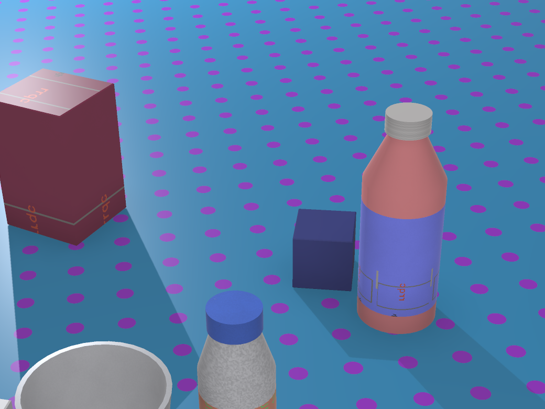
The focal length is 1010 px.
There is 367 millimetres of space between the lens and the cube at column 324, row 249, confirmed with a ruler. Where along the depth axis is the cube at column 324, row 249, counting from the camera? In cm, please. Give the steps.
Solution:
Depth = 36.7 cm (as stated)
There's nothing to calculate: the depth is 36.7 cm.
